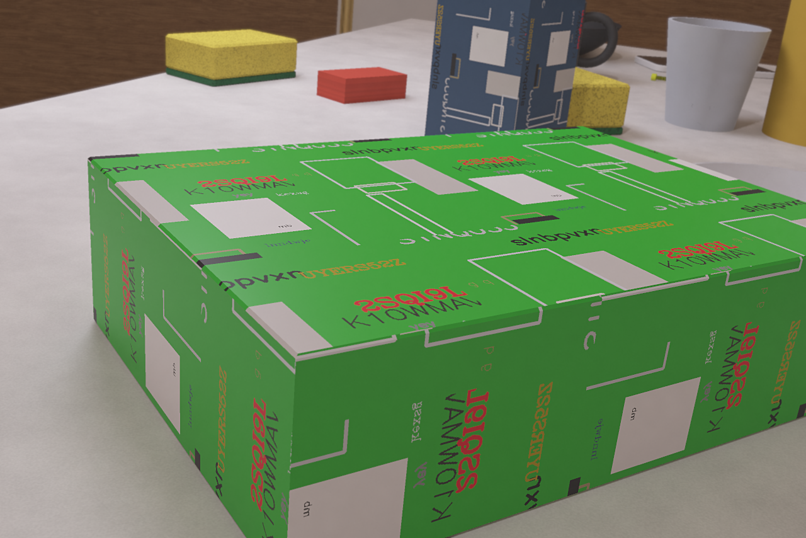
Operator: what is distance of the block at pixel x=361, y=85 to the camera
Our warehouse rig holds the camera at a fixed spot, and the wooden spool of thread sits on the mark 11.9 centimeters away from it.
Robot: 76 centimeters or so.
